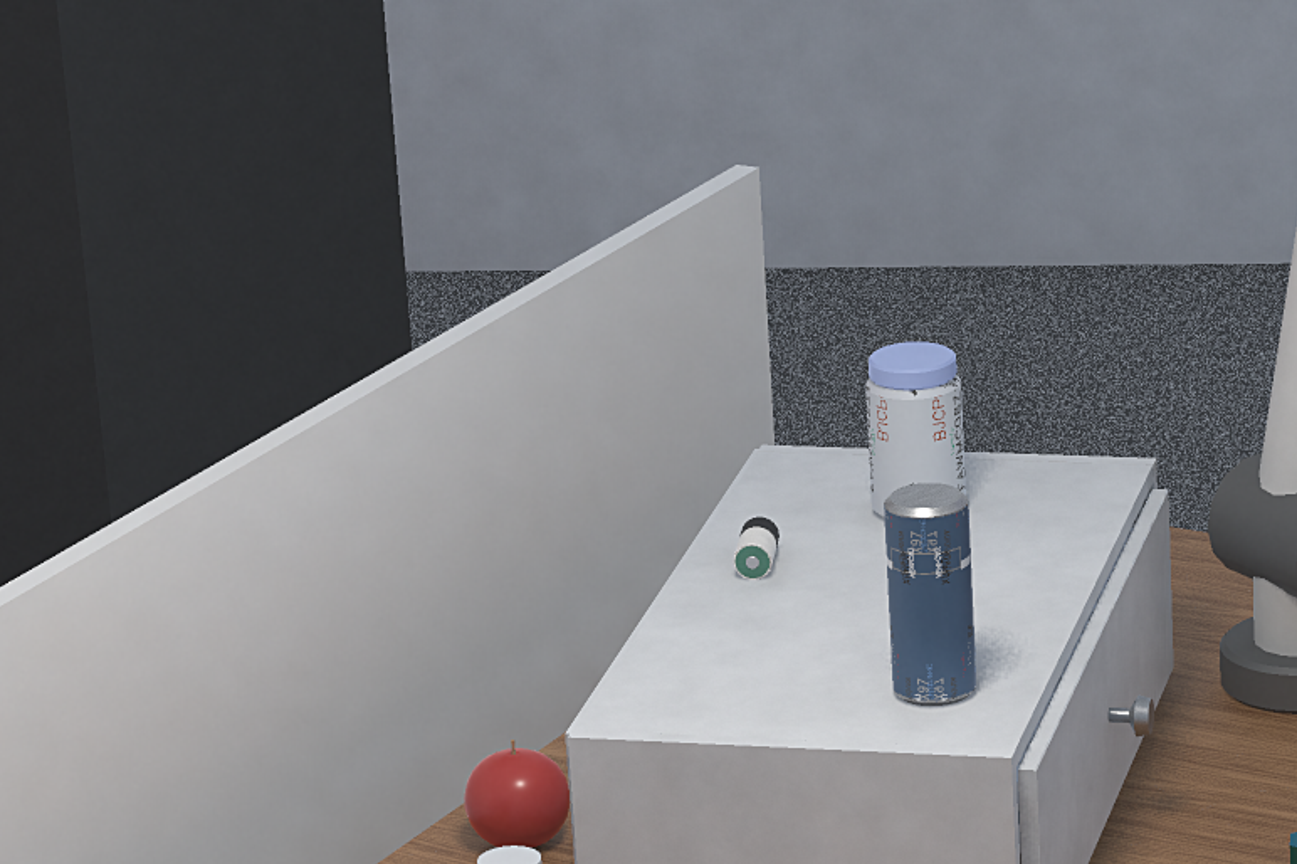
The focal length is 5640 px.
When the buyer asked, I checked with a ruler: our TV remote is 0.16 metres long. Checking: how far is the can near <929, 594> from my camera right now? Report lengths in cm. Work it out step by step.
Physical size ~ 14.1 cm
Opposite edges: (925, 483), (935, 704)
Size in the image = sqrt((935 - 925)**2 + (704 - 483)**2) = 221 px
Distance = focal length * physical size / size in the image = 5640 * 14.1 / 221 = 359.8 cm
